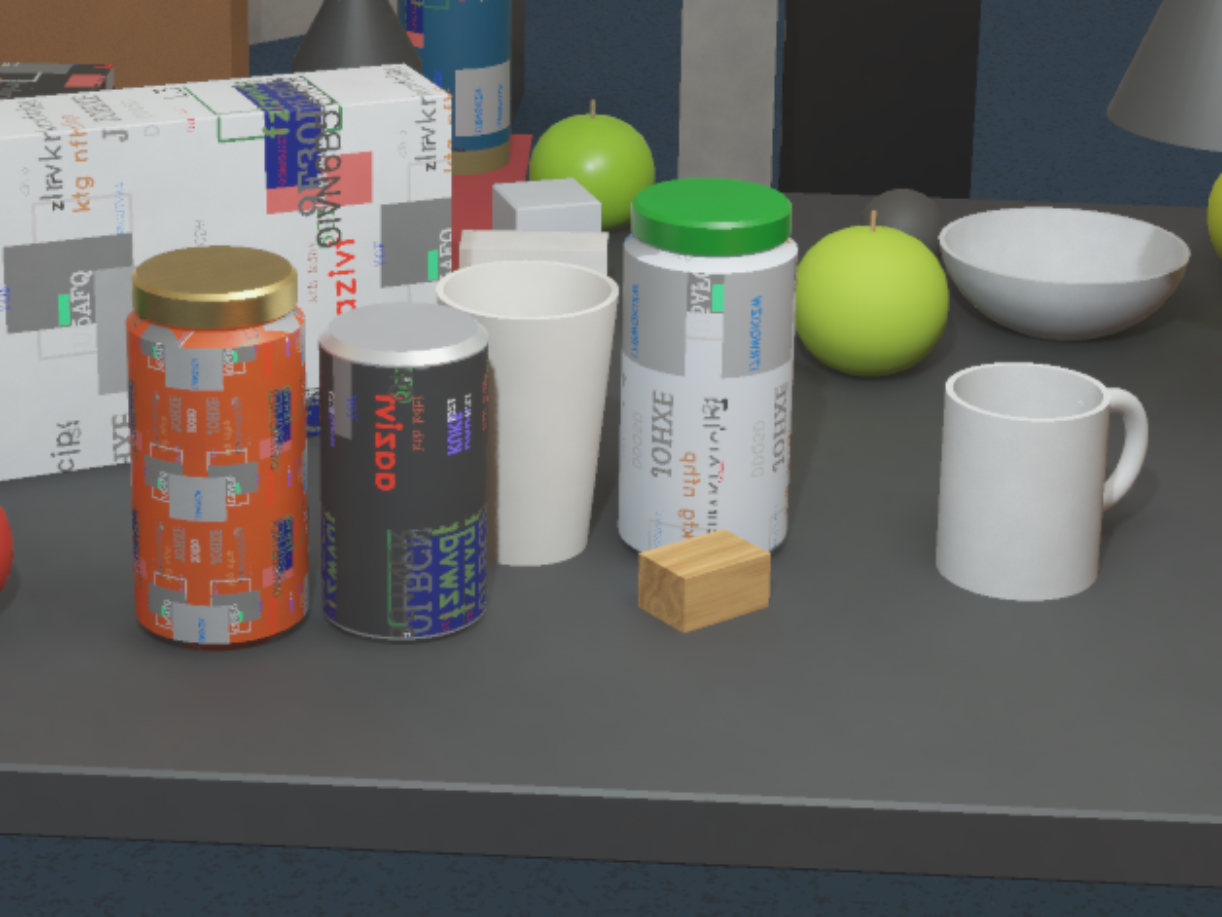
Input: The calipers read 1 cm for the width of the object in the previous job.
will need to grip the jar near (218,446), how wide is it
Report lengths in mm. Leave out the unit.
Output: 66
